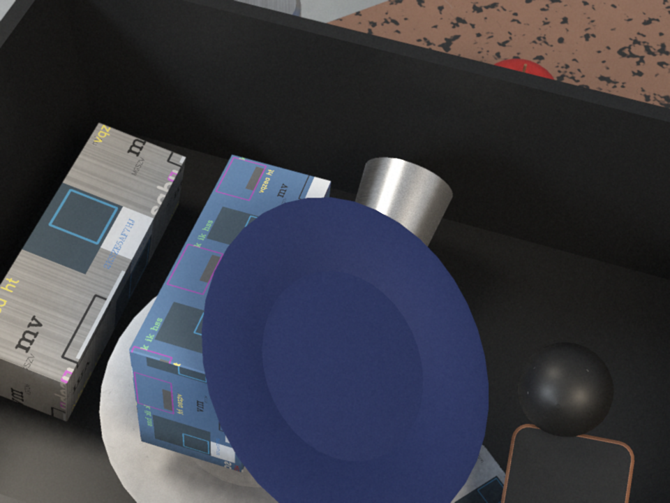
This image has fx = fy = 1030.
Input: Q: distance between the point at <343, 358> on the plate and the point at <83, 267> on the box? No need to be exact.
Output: 23 centimetres
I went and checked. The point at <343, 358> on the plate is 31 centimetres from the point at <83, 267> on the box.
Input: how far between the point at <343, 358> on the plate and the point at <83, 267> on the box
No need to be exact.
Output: 31 centimetres
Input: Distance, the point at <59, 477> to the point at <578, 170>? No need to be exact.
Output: 57 centimetres
